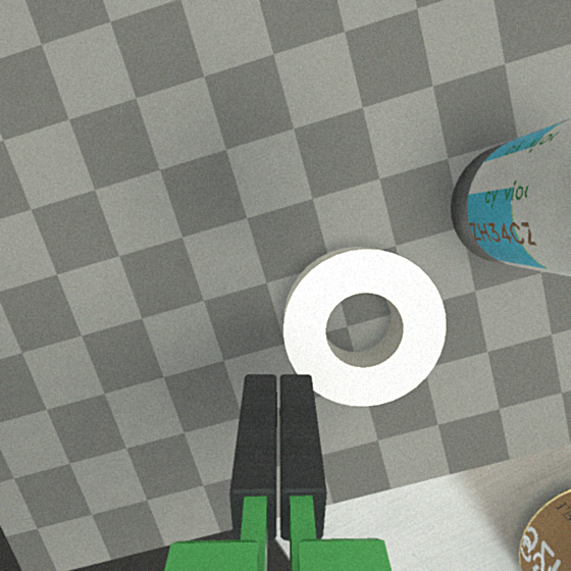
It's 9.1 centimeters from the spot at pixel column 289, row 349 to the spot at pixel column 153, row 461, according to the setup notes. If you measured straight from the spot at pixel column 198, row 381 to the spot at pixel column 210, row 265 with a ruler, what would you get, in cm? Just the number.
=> 5.4
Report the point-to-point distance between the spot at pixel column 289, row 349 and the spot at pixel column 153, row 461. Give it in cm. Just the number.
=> 9.1
